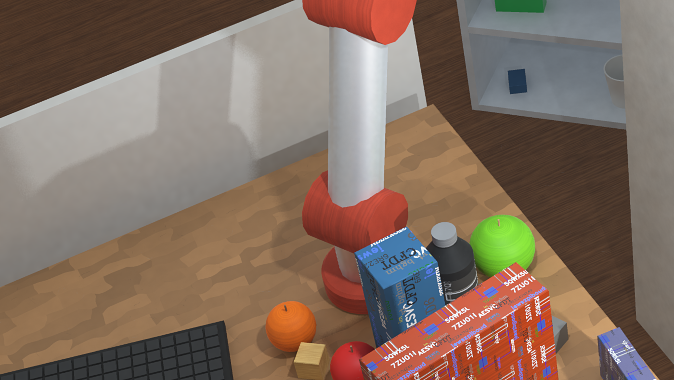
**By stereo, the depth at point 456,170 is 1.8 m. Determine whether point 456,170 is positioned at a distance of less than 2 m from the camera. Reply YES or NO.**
YES.

